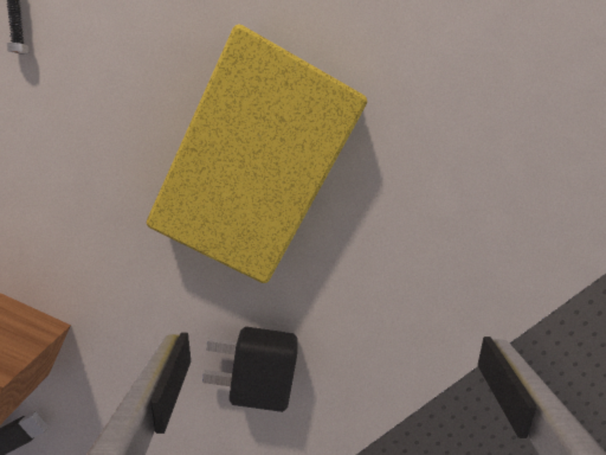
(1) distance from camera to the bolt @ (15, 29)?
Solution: roughly 8in
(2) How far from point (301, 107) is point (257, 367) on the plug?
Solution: roughly 5.6in
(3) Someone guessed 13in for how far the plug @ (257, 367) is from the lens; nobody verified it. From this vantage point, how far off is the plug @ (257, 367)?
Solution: roughly 9.2in
